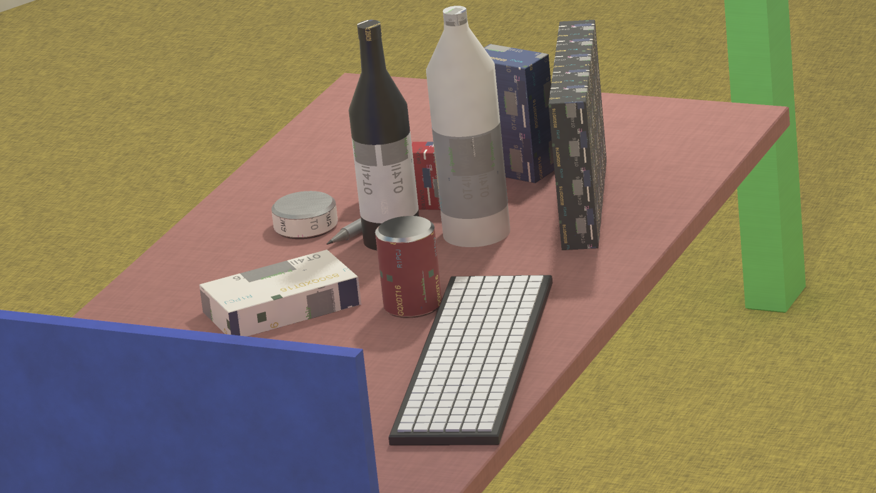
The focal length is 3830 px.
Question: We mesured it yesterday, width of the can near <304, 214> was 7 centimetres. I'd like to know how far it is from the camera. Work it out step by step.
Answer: Physical span = 7.0 cm, as given
Edge pixels: (273, 218), (336, 211)
Span in pixels = sqrt((336 - 273)^2 + (218 - 211)^2) = 63 px
Distance = focal length * physical span / span in pixels = 3830 * 7.0 / 63 = 425.6 cm
